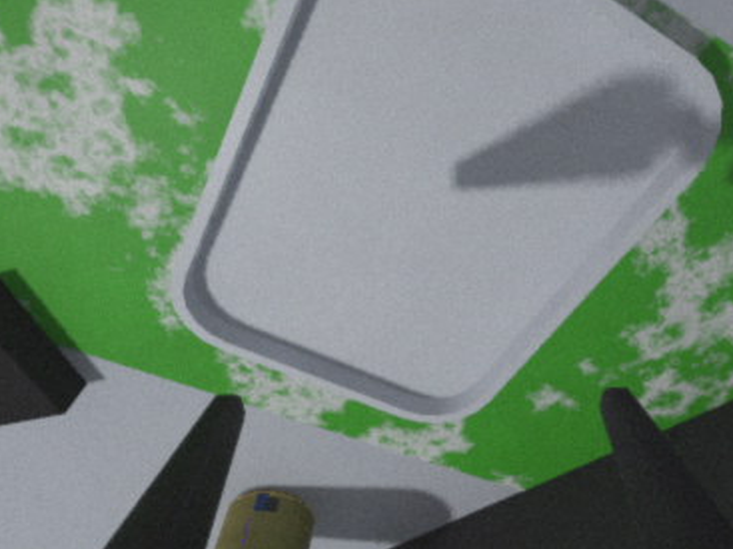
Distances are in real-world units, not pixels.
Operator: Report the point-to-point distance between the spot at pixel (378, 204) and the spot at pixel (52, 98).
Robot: ~12.3 cm
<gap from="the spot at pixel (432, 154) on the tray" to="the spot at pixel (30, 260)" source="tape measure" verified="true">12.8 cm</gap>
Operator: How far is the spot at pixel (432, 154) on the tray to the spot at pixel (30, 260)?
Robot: 12.8 cm
